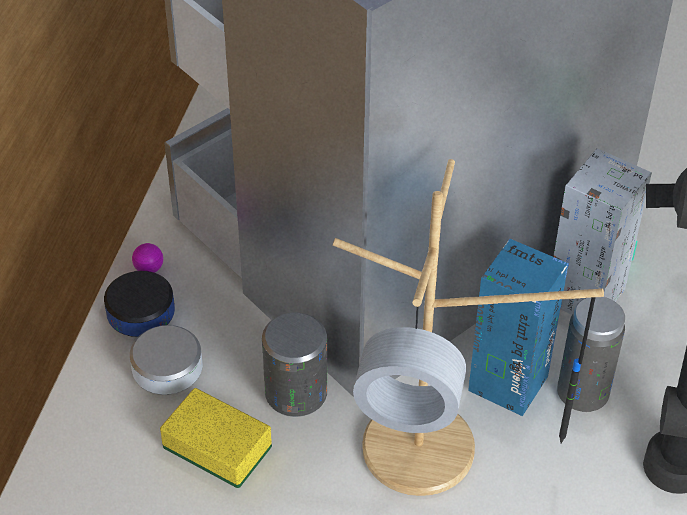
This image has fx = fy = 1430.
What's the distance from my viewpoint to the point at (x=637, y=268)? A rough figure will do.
6 feet
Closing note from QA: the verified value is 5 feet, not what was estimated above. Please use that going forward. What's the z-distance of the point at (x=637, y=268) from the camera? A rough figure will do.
5 feet
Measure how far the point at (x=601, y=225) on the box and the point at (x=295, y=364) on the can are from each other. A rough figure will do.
1 foot
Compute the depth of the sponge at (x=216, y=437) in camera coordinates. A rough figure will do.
4 feet
